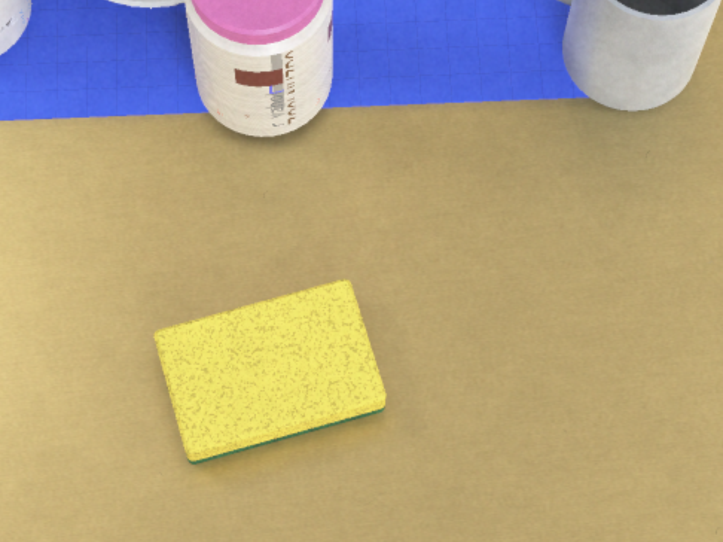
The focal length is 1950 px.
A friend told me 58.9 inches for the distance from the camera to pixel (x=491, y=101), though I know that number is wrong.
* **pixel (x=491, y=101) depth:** 45.5 inches.
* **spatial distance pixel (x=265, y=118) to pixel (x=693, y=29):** 9.6 inches.
